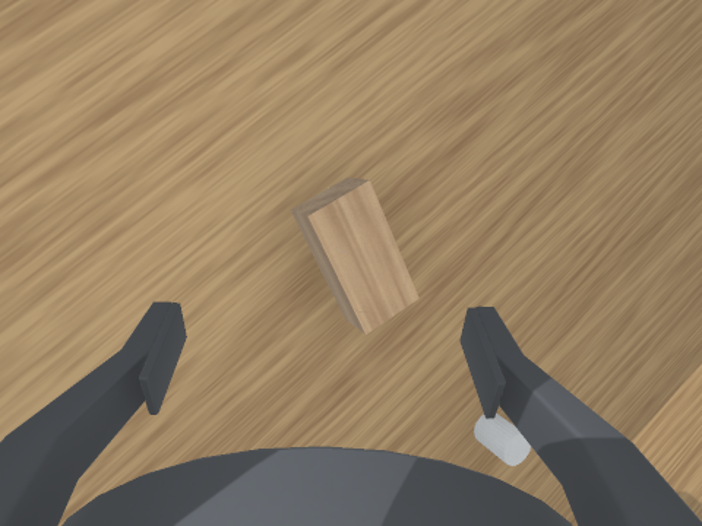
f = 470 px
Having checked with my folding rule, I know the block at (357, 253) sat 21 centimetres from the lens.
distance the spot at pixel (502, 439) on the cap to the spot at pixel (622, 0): 26.3 centimetres
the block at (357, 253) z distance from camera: 21 centimetres
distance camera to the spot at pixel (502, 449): 27.9 centimetres
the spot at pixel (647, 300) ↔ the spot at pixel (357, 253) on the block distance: 25.5 centimetres
